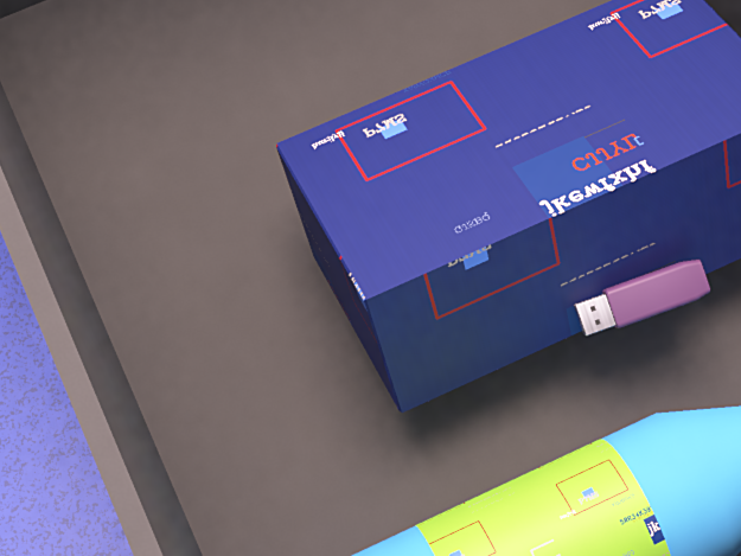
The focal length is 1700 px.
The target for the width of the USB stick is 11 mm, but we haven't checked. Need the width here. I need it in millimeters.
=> 15
